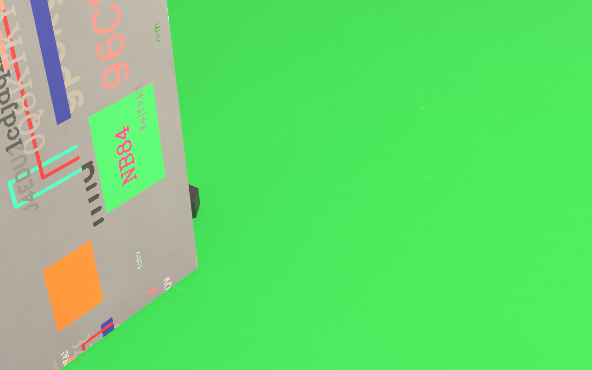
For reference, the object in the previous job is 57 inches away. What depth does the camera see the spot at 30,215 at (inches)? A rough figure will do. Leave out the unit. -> 12
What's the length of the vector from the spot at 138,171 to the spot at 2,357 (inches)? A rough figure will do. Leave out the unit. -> 3
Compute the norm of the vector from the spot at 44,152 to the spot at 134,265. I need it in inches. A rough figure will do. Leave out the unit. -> 3
